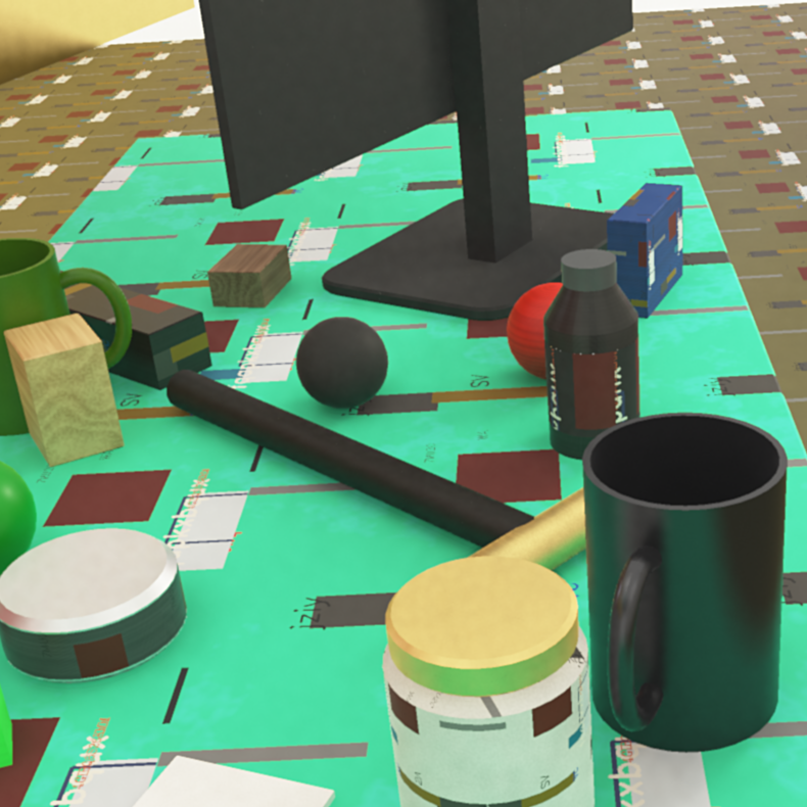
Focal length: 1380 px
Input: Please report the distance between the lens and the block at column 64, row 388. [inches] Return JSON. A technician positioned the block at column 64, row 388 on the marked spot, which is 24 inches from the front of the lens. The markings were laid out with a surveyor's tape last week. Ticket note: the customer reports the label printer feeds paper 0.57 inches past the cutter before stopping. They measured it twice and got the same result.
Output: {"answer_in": 24}
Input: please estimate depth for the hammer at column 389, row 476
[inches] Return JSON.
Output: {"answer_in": 22}
